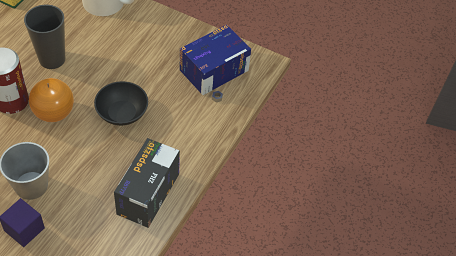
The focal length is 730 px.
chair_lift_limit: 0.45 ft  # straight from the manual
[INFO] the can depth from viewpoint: 4 ft
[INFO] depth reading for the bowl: 5 ft
